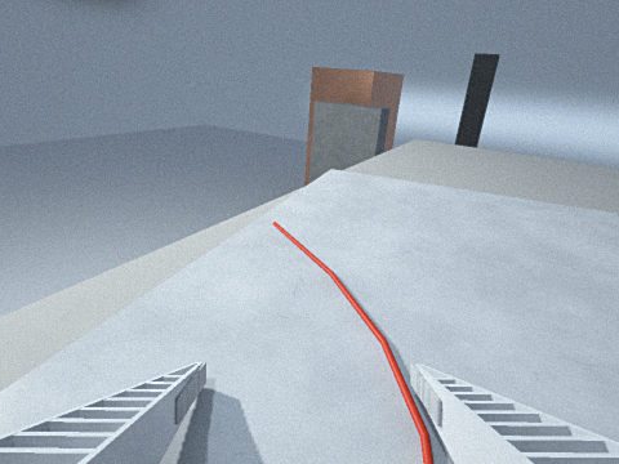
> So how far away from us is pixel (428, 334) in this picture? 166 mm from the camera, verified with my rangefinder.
166 mm
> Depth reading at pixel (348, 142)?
1836 mm
